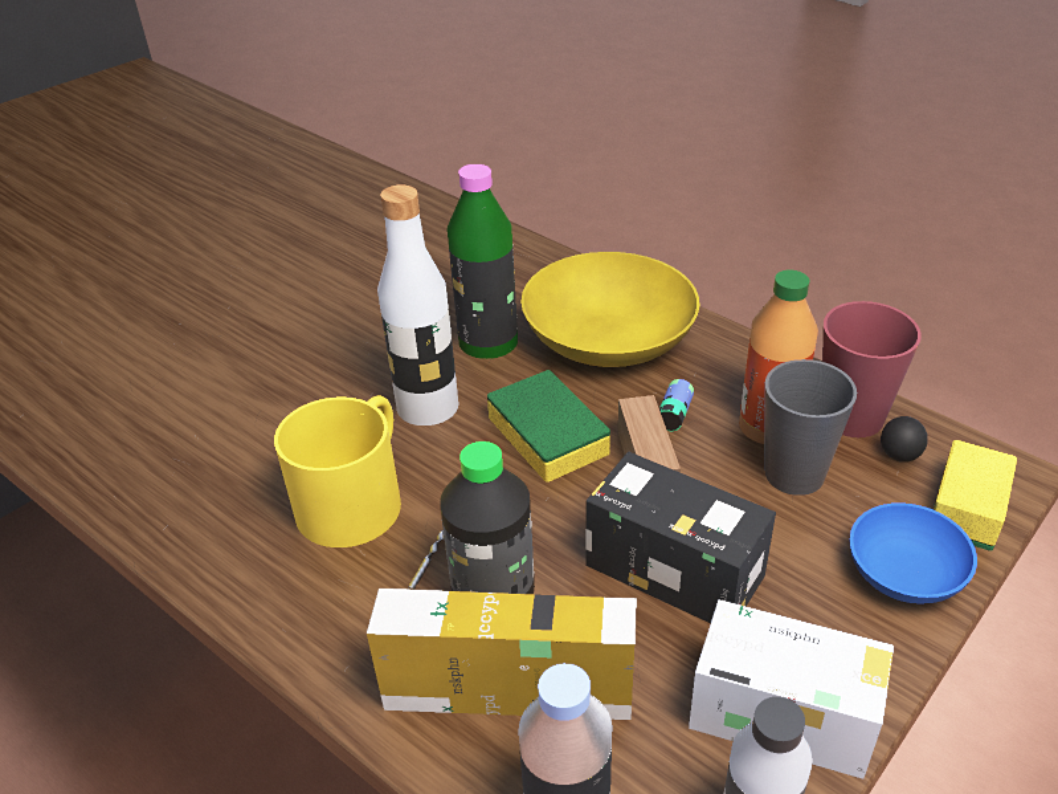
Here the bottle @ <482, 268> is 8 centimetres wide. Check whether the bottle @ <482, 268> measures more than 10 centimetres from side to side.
no
